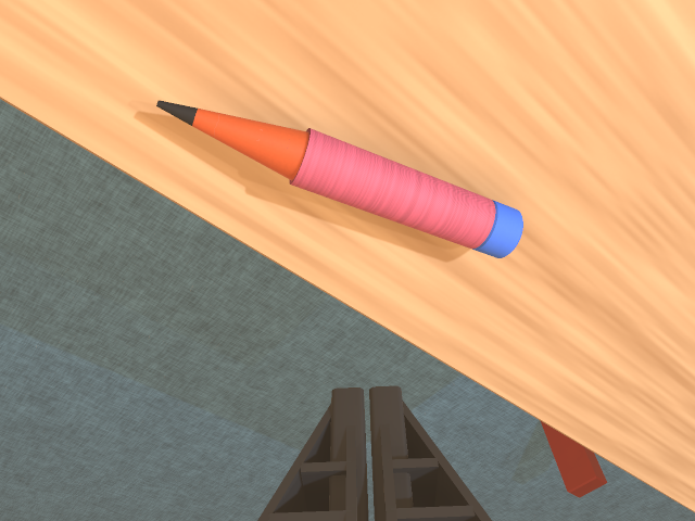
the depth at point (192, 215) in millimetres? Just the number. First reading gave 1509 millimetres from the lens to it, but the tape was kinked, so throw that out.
1256

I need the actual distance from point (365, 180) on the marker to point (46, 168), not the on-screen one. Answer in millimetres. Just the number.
1194

